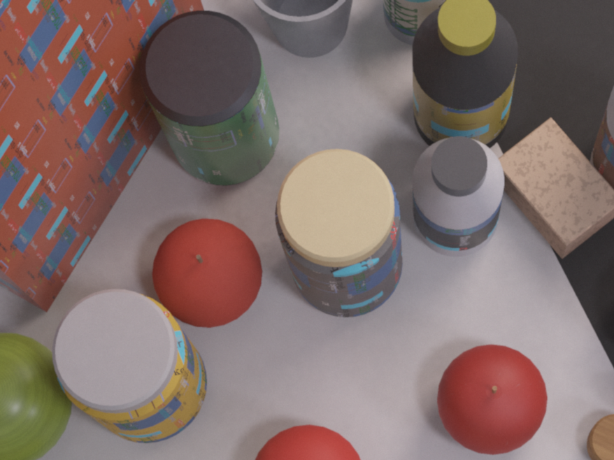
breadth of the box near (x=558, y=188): 48 mm
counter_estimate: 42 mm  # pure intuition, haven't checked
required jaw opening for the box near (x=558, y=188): 48 mm
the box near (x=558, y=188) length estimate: 68 mm
